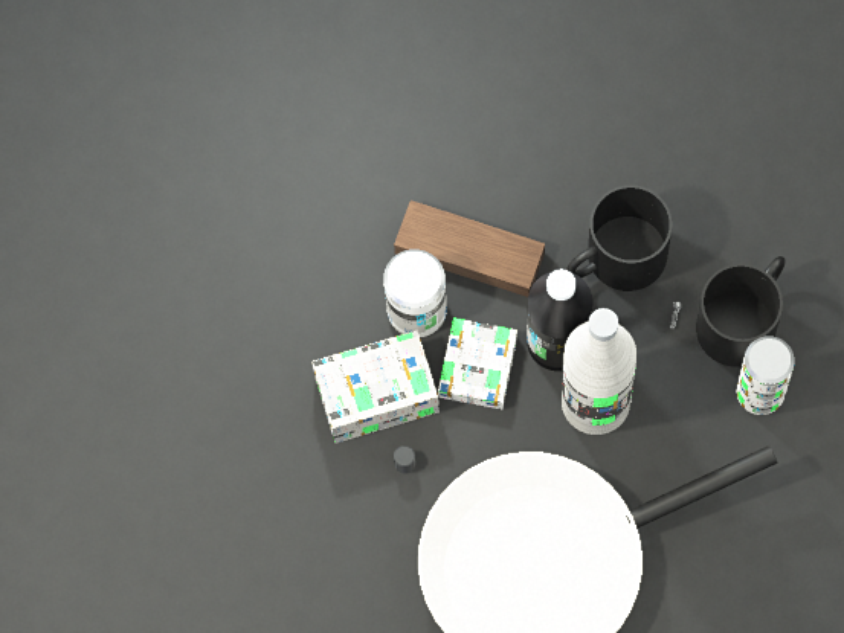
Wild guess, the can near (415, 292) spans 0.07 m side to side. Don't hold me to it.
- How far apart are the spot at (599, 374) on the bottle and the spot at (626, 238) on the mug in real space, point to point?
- My estimate is 0.3 m.
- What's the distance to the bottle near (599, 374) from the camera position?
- Maybe 3.39 m.
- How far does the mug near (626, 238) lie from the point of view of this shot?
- The mug near (626, 238) sits about 3.65 m away.
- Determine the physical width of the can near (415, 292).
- About 0.06 m.
